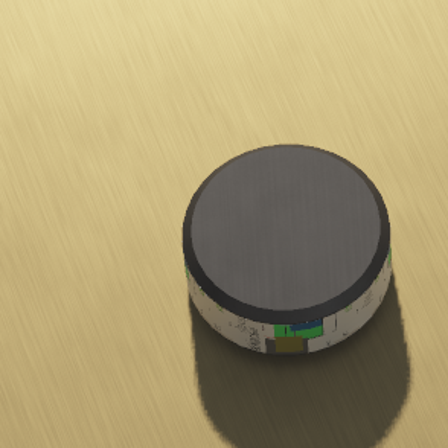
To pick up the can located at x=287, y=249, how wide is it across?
Roughly 0.3 feet.
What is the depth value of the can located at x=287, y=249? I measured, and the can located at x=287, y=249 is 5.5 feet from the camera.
Depth: 5.5 feet.
